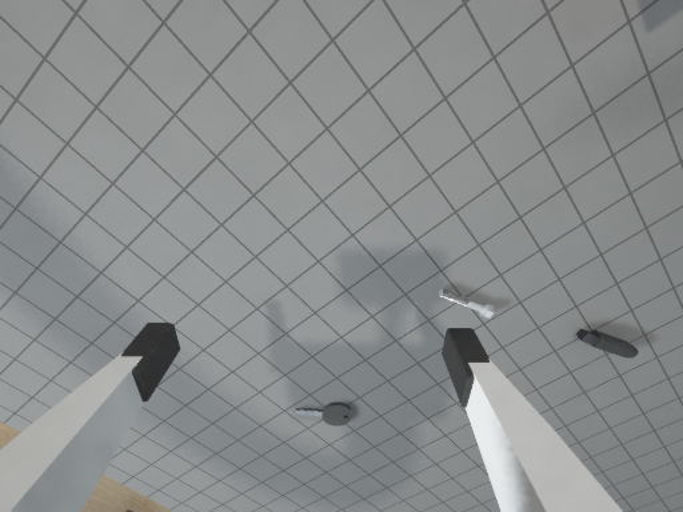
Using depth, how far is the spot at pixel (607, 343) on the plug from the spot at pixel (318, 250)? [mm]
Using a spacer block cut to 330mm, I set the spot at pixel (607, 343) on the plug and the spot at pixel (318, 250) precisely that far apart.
330mm
